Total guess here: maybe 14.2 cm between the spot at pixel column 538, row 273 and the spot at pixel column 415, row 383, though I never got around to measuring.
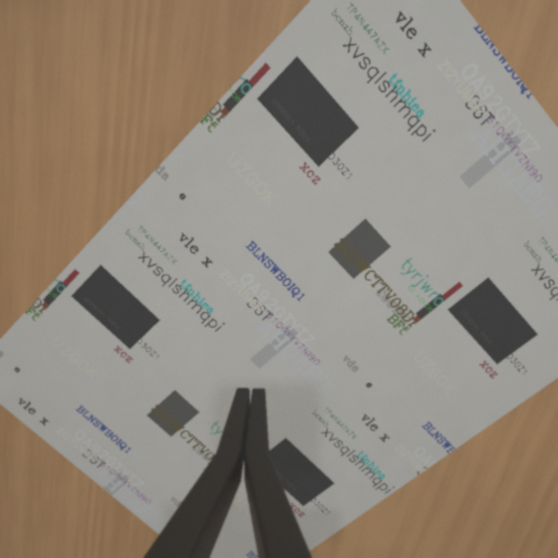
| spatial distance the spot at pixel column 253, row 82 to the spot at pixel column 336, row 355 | 13.4 cm |
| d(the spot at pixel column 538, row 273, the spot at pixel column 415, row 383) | 7.9 cm |
